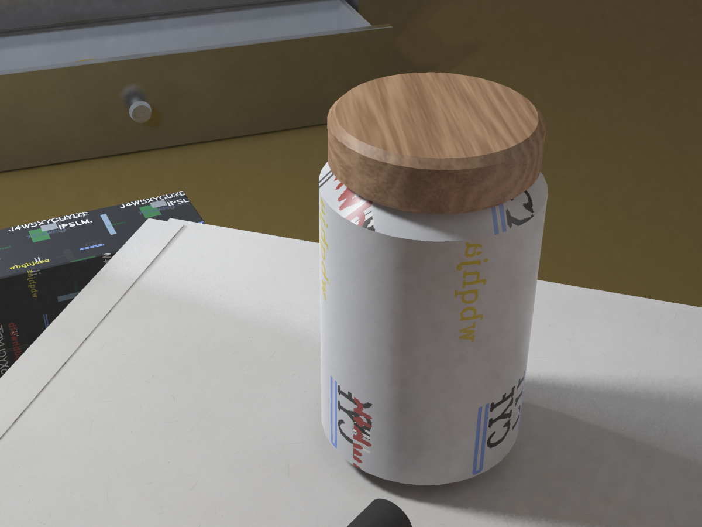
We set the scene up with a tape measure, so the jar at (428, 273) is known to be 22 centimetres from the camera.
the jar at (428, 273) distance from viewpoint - 22 centimetres
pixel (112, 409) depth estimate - 28.3 centimetres
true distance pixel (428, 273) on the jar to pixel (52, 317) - 39 centimetres
